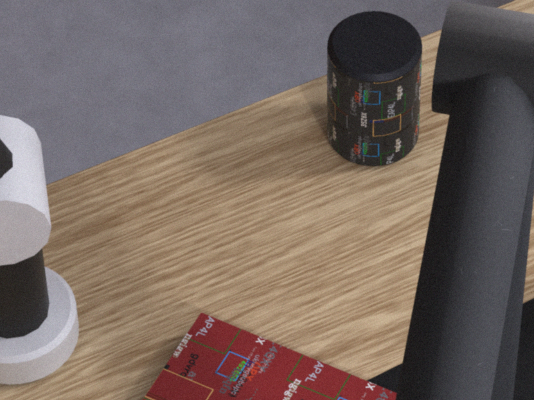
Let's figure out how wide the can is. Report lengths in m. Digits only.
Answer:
0.07
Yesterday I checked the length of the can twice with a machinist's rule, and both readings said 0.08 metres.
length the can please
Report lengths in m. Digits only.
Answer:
0.08
